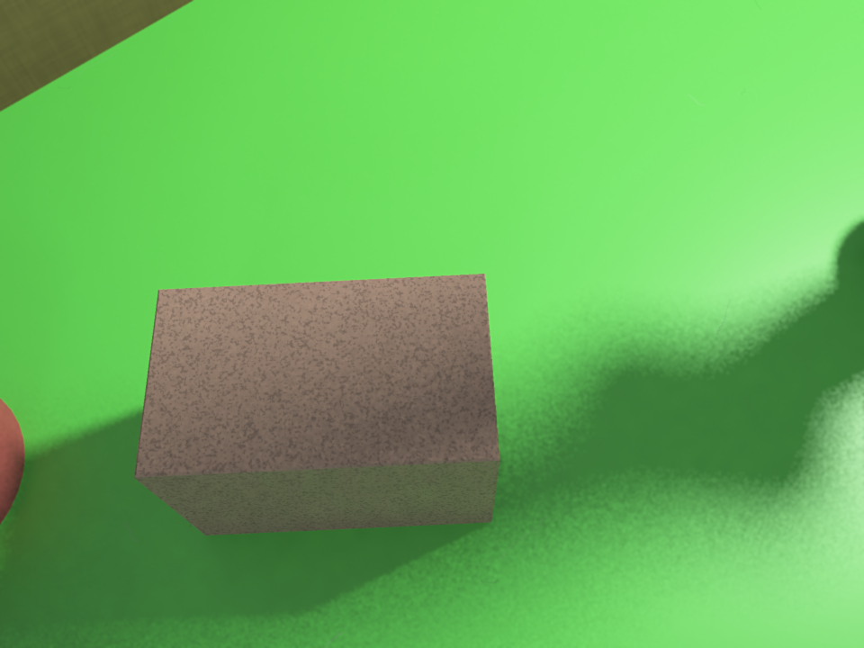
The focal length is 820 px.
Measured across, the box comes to 117 mm.
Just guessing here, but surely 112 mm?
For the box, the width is 117 mm.
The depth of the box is 274 mm.
